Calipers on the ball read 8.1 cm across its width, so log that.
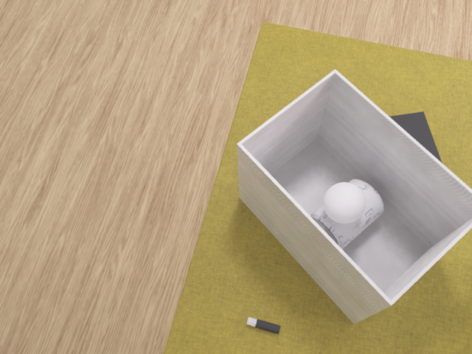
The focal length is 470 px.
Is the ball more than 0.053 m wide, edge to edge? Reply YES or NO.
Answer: YES
